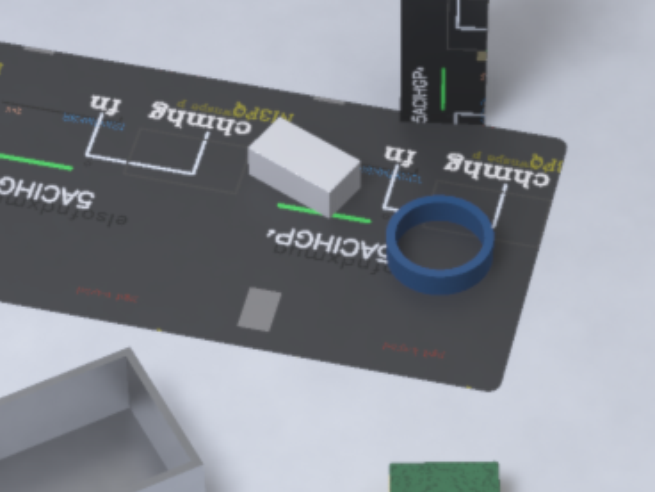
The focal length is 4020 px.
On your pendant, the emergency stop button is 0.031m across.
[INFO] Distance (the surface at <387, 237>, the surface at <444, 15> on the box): 0.2m
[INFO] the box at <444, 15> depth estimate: 3.42m
